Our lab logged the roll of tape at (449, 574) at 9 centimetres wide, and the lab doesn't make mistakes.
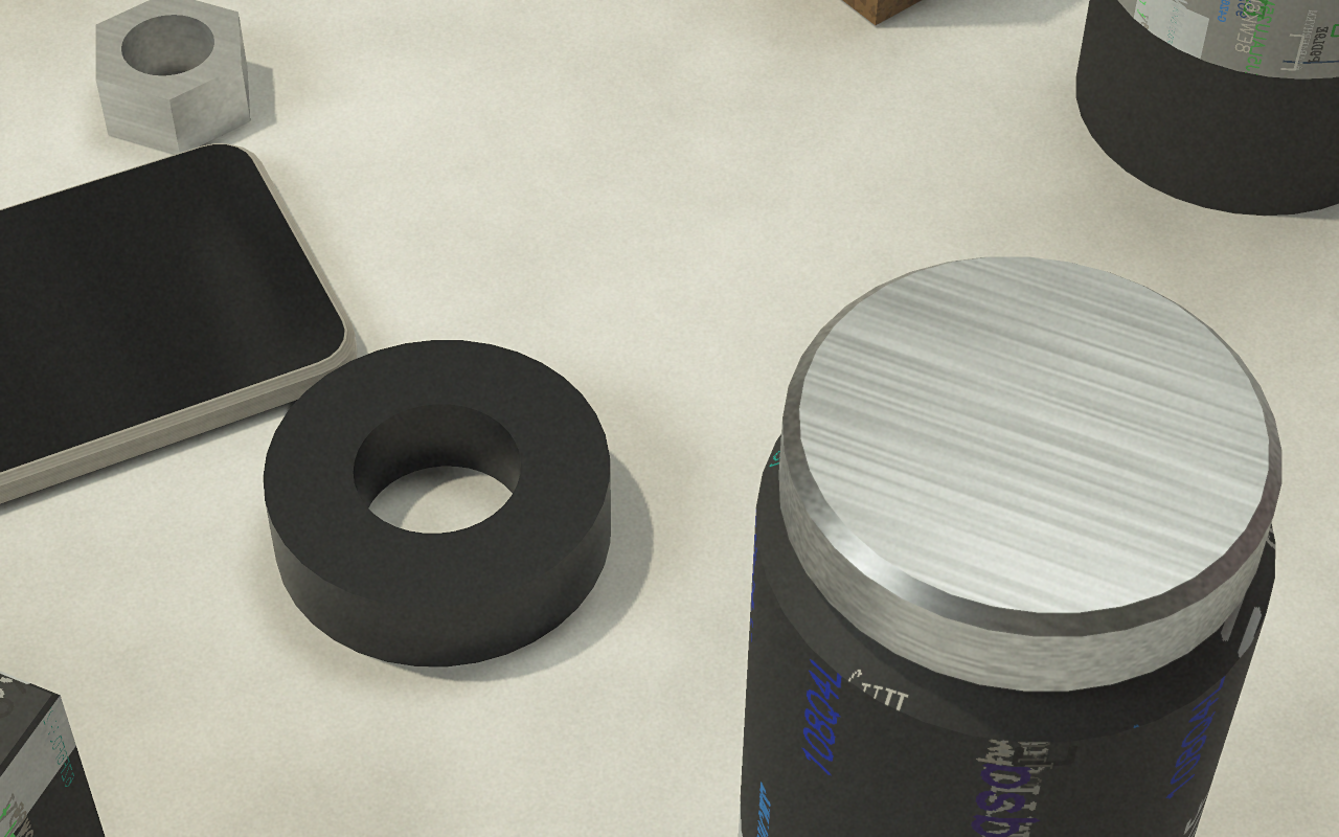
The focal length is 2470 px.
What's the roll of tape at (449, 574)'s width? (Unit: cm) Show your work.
Physical size ≈ 9.0 cm (your figure)
Answer: 9.0 cm
